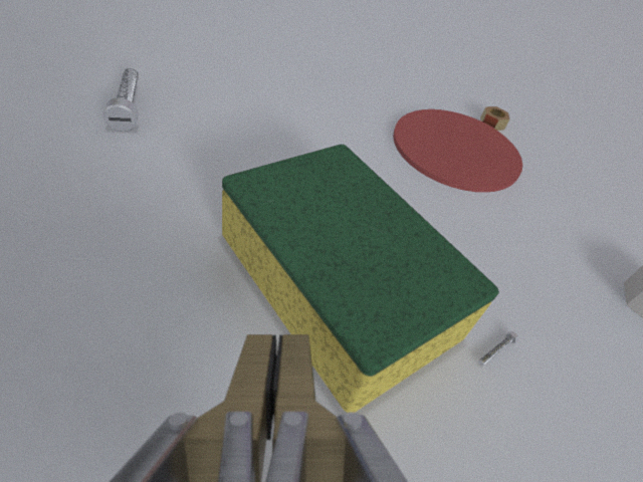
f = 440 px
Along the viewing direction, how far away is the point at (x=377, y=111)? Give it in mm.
346 mm.

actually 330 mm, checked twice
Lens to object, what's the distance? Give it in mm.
330 mm.

